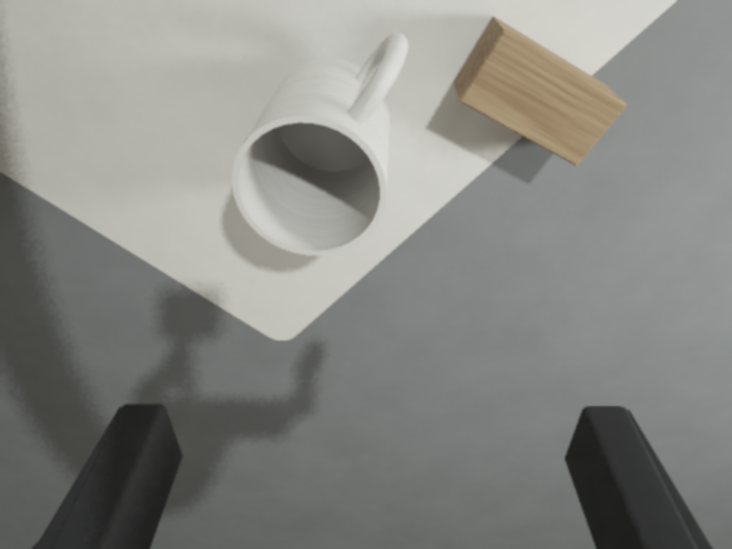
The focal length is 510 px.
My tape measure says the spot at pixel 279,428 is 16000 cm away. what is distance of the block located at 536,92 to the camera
26.9 cm
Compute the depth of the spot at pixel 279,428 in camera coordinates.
Roughly 52.2 cm. The 16000 cm figure must have the wrong number or unit.
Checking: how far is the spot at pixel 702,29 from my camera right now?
28.1 cm
